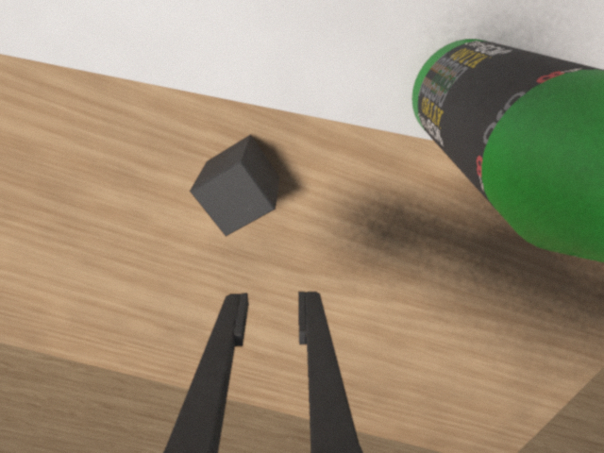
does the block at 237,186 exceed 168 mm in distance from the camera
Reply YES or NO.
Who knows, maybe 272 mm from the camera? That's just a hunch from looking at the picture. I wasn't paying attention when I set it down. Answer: YES
